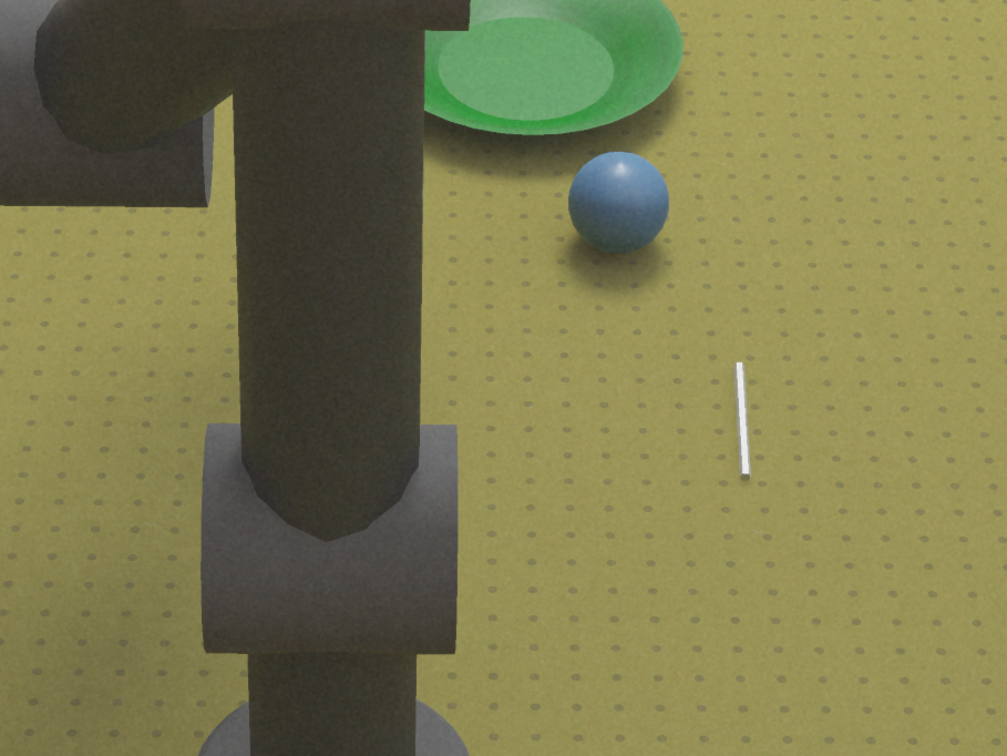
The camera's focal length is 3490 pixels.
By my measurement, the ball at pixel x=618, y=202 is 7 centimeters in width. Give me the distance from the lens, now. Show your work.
True span ≈ 7.0 cm (your figure)
Opposite edges: (568, 202), (668, 202)
Span in the image = 668 − 568 = 100 px
Depth = focal length × true span / span in the image = 3490 × 7.0 / 100 = 244.3 cm
